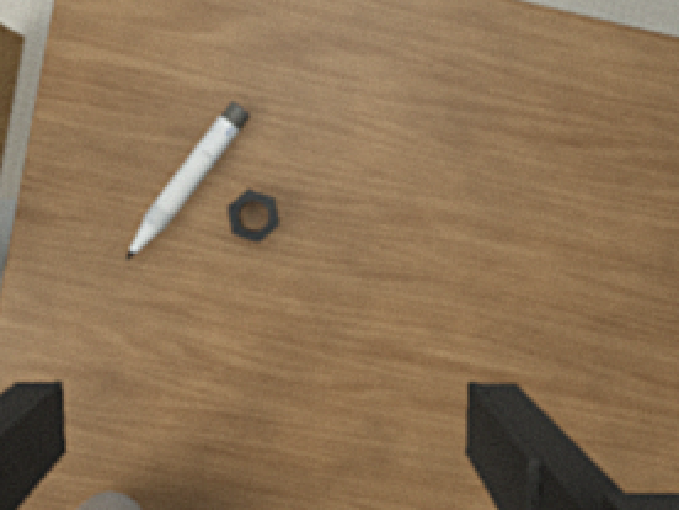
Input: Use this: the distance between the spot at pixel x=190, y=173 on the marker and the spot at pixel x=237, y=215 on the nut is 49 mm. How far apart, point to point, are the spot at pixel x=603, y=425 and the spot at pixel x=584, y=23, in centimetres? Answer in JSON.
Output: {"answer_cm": 33.3}
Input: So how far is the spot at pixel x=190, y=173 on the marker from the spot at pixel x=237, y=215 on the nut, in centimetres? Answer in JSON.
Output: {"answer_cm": 4.9}
